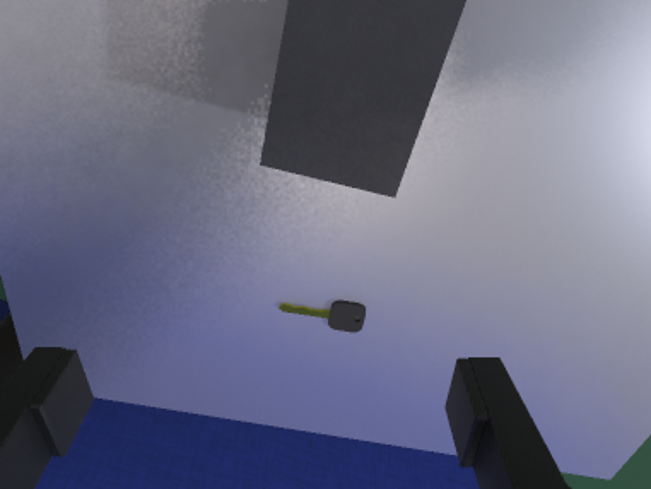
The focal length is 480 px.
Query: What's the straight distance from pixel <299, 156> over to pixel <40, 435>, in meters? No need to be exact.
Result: 0.13 metres.
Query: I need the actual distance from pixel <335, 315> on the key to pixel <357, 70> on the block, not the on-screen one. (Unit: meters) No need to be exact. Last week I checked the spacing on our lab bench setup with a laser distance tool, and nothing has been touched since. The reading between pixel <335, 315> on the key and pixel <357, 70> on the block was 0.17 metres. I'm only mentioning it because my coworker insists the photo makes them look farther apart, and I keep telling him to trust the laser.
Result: 0.17 metres.
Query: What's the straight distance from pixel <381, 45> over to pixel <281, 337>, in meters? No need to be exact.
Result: 0.21 metres.
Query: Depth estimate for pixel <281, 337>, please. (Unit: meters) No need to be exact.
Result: 0.32 metres.
